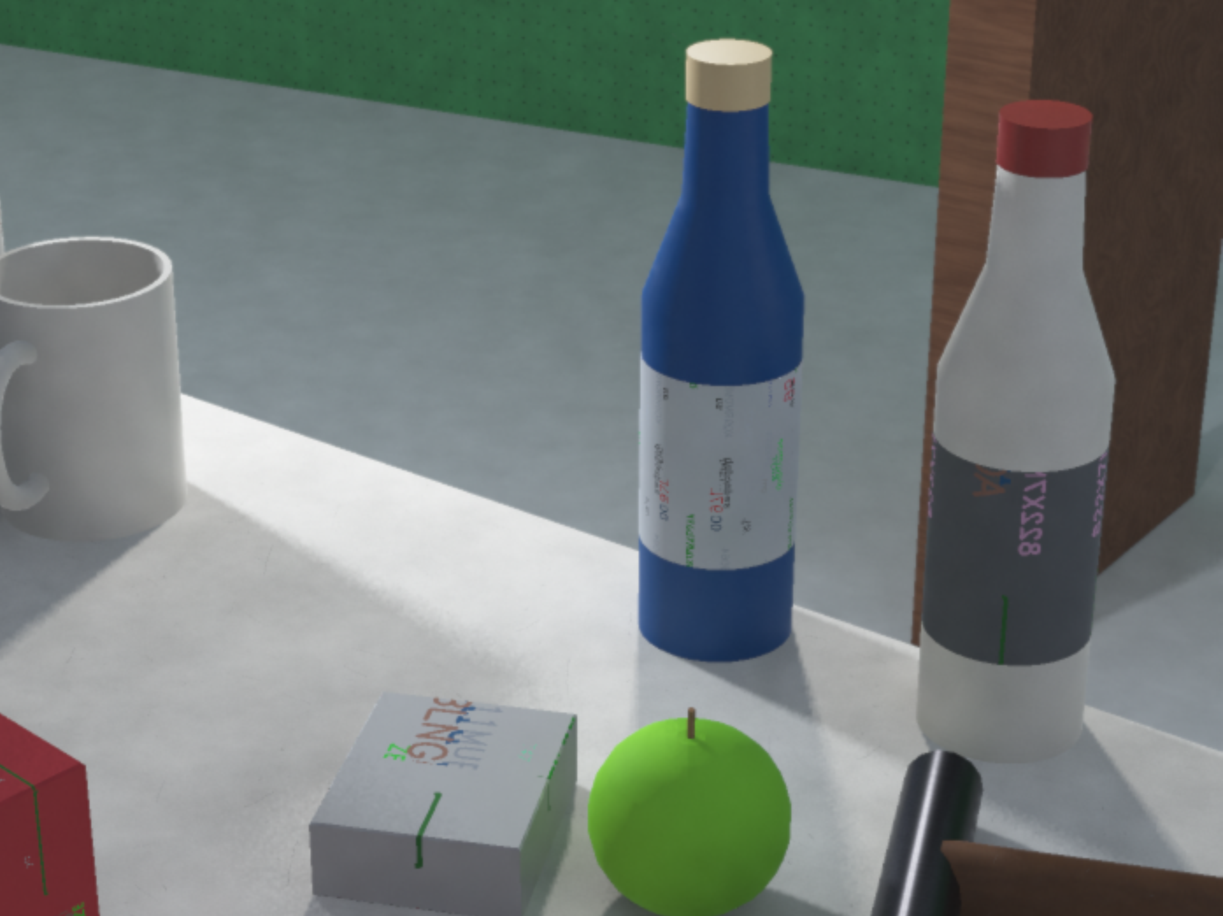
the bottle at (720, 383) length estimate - 235mm.
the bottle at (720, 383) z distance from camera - 940mm.
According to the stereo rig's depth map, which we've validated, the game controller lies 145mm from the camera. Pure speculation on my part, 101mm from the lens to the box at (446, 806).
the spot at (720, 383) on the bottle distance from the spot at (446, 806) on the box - 192mm.
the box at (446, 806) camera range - 850mm.
